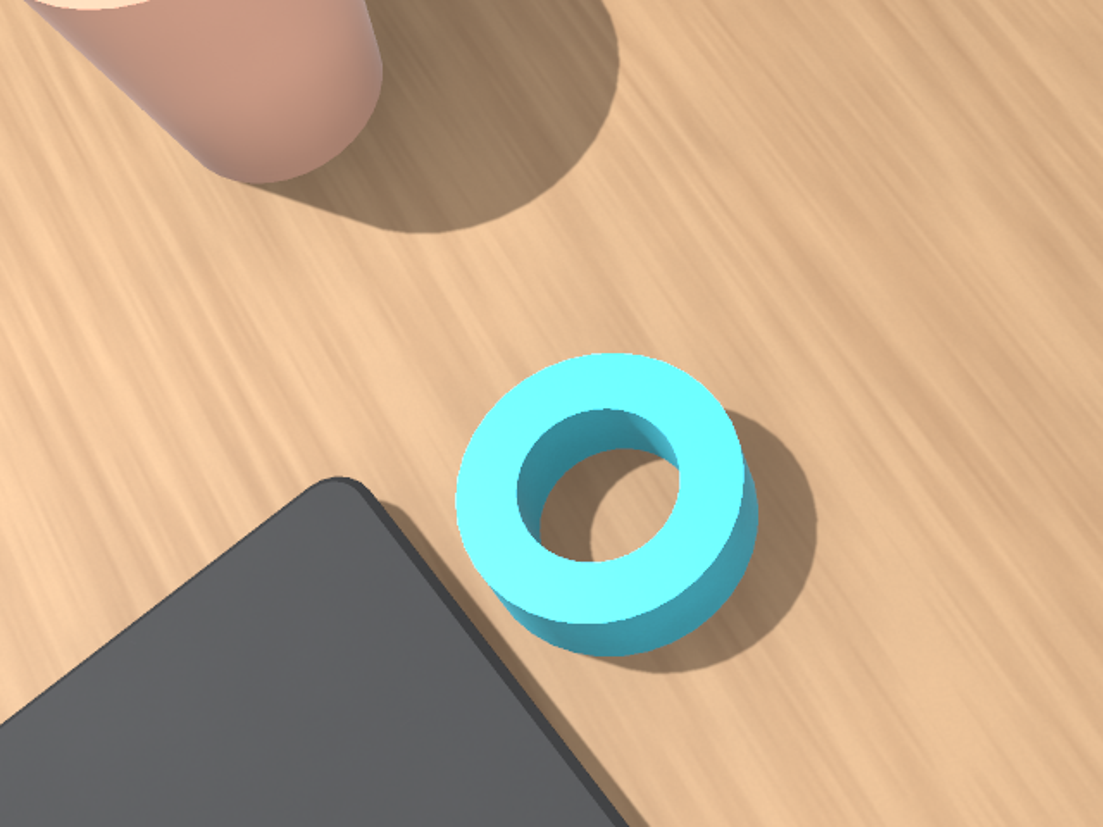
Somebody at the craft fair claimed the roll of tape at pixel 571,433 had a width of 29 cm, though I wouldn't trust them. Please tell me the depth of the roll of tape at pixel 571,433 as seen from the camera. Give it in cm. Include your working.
Physical span ≈ 5.5 cm
Edge pixels: (477, 571), (736, 441)
Span in pixels = sqrt((736 - 477)^2 + (571 - 441)^2) = 290 px
Focal length ≈ 2030 px
Distance from the camera = focal length * physical span / span in pixels = 2030 * 5.5 / 290 = 38.5 cm
